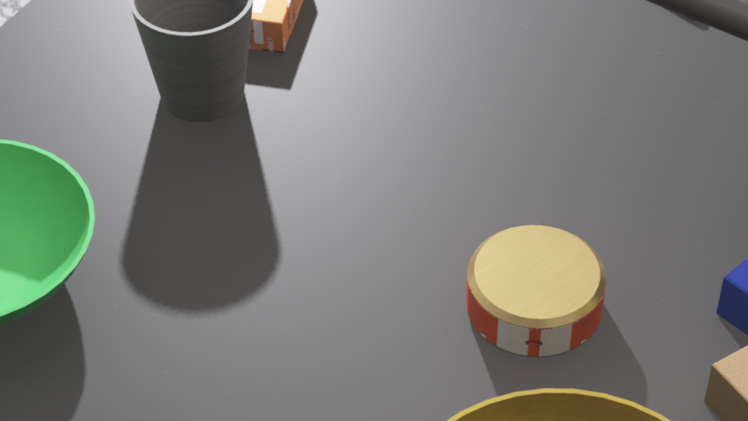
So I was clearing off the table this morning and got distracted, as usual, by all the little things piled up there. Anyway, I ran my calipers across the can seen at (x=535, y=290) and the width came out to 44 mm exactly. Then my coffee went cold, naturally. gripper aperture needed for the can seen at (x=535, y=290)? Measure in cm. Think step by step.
Actual size = 4.4 cm (from the question)
Answer: 4.4 cm
